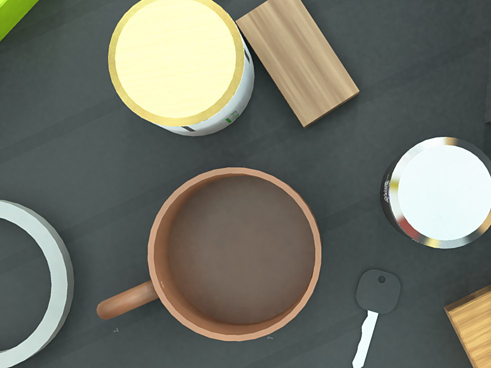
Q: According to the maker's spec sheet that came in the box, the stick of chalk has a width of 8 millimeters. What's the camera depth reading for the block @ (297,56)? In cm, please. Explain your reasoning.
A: Physical size ≈ 3.6 cm
Opposite edges: (269, 74), (325, 38)
Size in the image = √((325 − 269)² + (74 − 38)²) = 67 px
Focal length ≈ 1660 px
Distance = focal length × physical size ÷ size in the image = 1660 × 3.6 ÷ 67 = 89.2 cm
